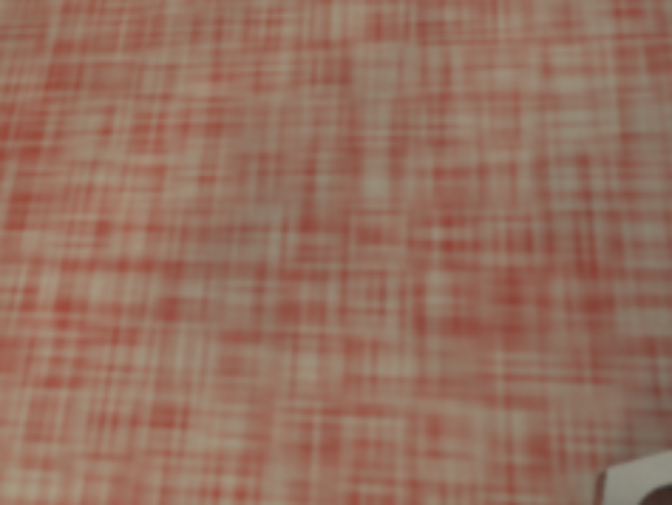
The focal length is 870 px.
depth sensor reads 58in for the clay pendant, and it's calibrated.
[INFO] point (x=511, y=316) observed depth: 7in
